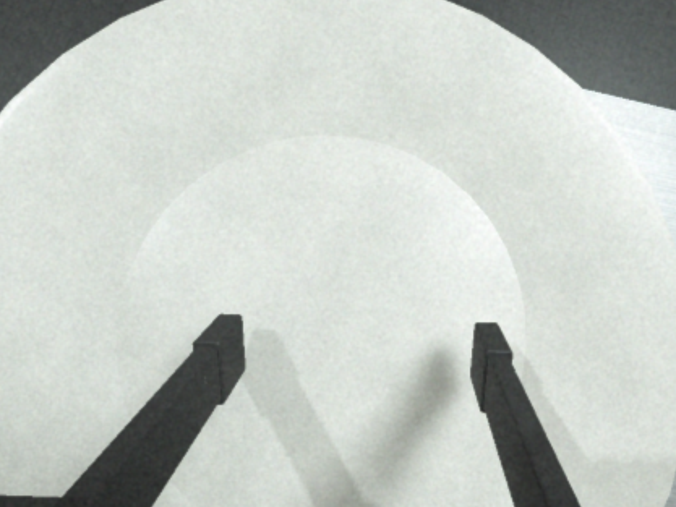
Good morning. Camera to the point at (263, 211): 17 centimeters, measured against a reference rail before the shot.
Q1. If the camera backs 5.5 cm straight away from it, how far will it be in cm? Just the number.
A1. 22.5

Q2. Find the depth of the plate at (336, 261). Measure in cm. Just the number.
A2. 16.7

